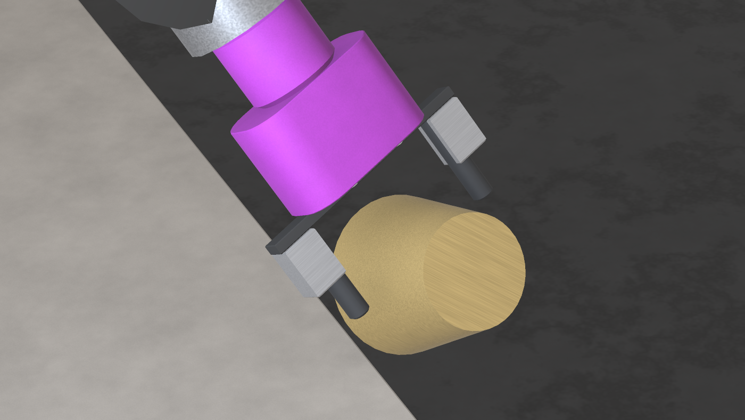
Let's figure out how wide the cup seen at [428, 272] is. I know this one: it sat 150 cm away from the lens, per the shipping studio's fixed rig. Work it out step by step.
Distance ≈ 150.0 cm, as given
Opposite edges: (348, 276), (525, 270)
Span in pixels = √((525 − 348)² + (276 − 270)²) = 177 px
Focal length ≈ 2180 px
Real span = distance × span in pixels / focal length = 150.0 × 177 / 2180 = 12.2 cm
